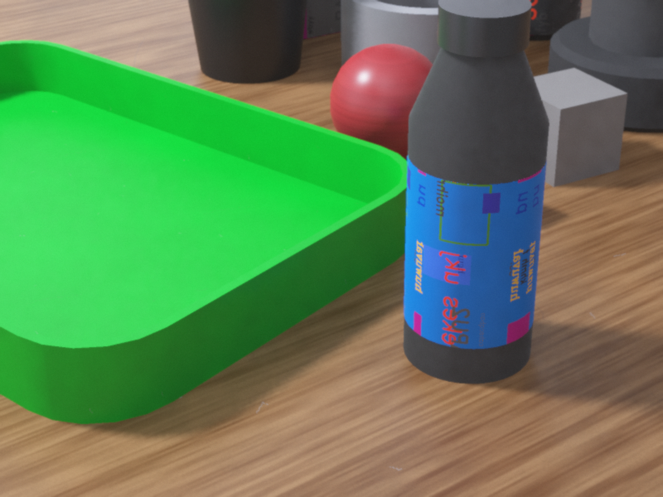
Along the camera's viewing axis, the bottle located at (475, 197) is 0.41 m out.
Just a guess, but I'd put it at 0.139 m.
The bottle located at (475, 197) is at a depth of 0.41 m.
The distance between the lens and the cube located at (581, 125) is 0.578 m.
